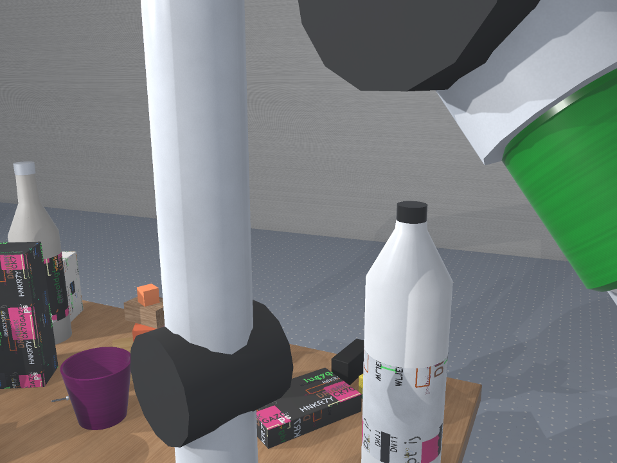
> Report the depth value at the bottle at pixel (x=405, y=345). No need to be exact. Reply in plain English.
Approximately 22 in.
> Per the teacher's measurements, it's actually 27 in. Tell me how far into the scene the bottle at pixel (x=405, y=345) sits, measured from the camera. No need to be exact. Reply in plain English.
Depth: 27 in.
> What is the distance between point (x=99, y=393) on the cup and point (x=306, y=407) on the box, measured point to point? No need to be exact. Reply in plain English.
I get 13 in.
